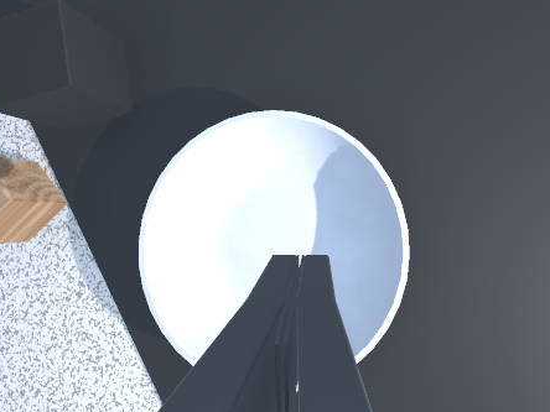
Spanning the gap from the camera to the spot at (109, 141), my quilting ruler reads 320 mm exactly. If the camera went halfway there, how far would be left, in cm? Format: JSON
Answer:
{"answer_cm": 16}
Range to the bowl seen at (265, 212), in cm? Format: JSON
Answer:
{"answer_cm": 27.4}
